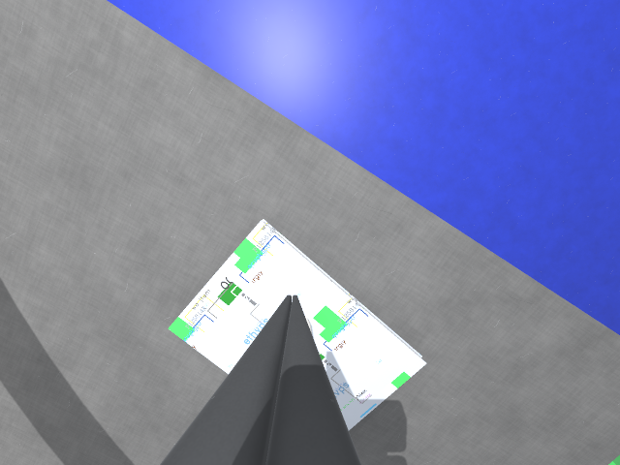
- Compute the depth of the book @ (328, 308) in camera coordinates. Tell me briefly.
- 25.4 cm, roughly.
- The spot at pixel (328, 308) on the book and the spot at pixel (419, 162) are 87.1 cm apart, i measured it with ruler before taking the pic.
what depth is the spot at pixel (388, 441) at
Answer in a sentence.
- The camera is 29.9 cm from the spot at pixel (388, 441).
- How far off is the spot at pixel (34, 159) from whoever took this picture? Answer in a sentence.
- The camera is 24.3 cm from the spot at pixel (34, 159).
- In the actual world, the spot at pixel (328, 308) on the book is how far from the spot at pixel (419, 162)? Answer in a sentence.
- No need to estimate: it's 87.1 cm.
